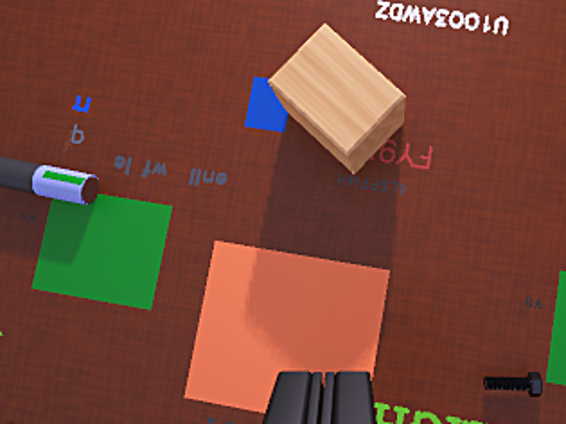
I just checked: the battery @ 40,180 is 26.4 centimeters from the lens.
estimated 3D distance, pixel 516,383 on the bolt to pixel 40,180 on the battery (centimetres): 23.2
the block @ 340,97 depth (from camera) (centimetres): 21.3
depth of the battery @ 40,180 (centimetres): 26.4
